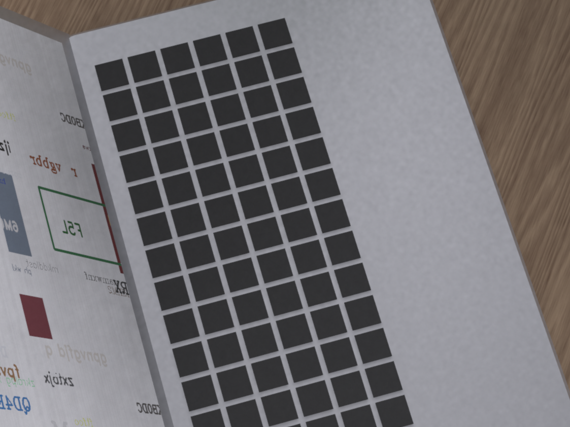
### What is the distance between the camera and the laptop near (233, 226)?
0.947 m

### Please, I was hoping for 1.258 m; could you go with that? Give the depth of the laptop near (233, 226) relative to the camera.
0.947 m

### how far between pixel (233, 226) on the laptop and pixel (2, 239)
0.15 m

